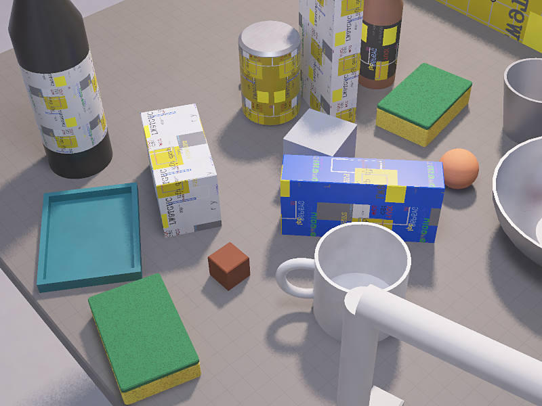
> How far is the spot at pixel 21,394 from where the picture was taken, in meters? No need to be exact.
1.66 metres
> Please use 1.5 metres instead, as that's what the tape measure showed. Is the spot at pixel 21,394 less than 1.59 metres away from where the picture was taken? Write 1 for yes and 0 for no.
1
